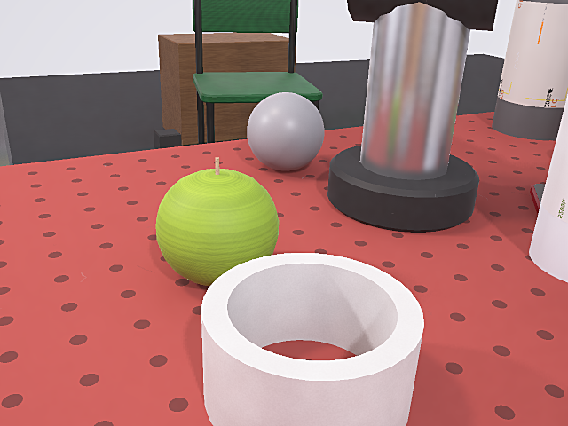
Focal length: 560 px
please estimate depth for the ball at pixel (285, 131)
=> About 19.7 inches from the camera.
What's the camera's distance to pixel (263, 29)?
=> 88.3 inches, roughly.
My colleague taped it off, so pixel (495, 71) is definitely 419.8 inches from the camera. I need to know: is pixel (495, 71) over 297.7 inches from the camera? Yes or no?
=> yes
